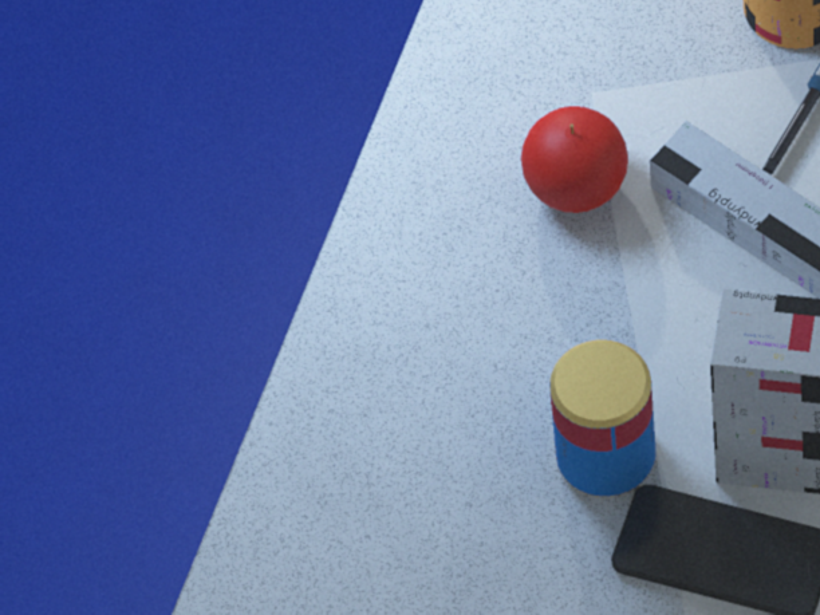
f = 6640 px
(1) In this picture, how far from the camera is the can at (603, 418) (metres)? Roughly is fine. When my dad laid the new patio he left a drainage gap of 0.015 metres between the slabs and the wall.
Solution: 4.8 metres
